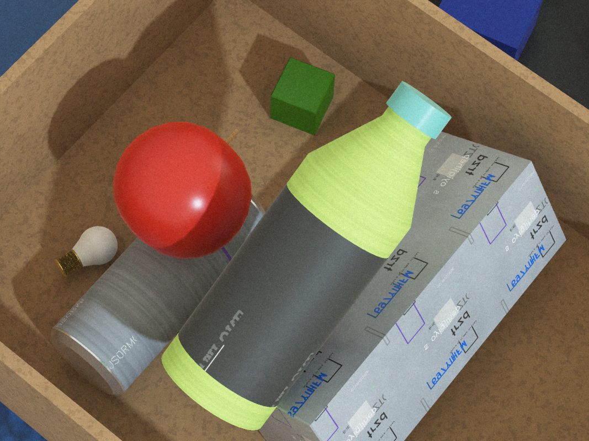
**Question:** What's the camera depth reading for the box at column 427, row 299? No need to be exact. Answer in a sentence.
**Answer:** It's about 82 cm away.

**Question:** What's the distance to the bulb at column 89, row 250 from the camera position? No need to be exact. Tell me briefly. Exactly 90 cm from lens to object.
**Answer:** 90 cm from the camera.

